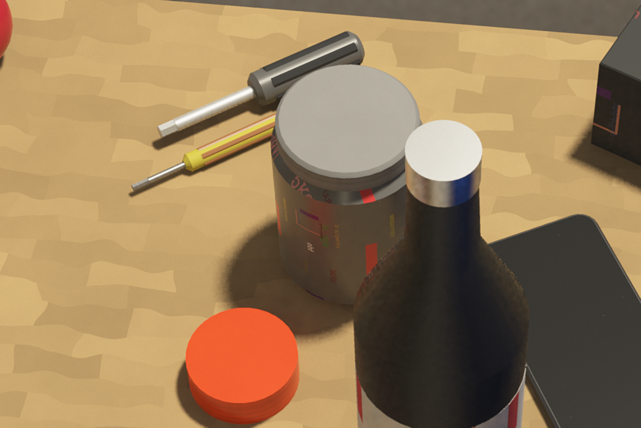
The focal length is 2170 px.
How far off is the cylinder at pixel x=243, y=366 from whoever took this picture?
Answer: Roughly 111.7 cm from the viewpoint.
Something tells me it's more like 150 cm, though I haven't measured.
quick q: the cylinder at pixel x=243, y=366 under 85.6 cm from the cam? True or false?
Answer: False.
